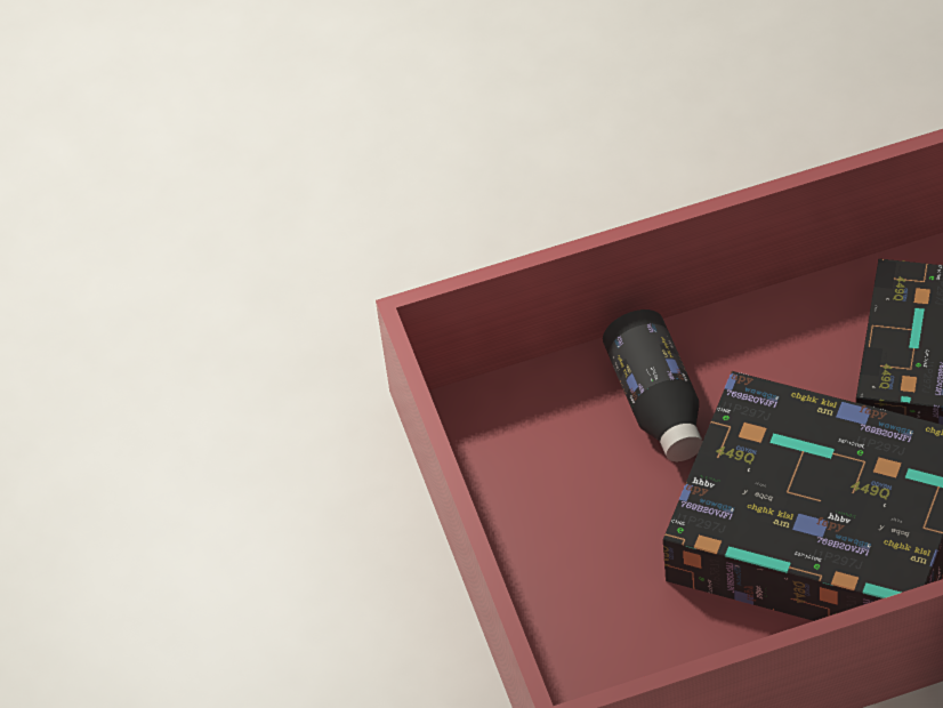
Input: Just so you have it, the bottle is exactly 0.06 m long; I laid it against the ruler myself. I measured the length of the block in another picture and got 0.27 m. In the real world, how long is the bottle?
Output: 0.06 m
